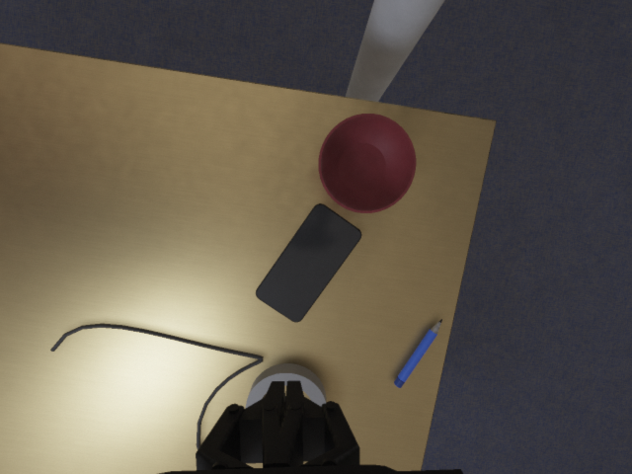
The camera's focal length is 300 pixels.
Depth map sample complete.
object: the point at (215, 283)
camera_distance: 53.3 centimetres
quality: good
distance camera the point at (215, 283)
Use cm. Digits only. 53.3
